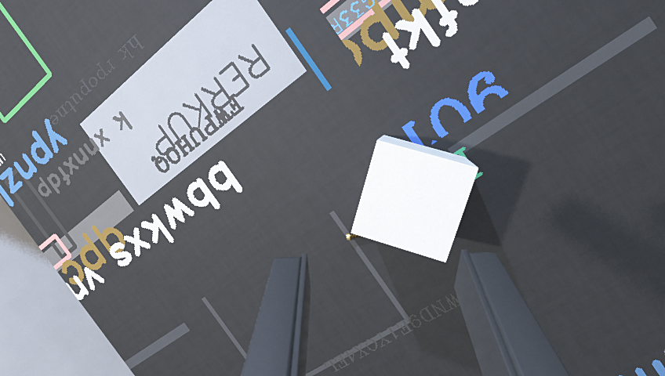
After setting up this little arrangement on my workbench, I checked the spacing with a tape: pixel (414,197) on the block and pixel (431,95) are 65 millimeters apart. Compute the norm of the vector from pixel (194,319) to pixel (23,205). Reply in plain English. 144 millimeters
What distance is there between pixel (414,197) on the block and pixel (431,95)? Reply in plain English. According to the information above, 65 millimeters.
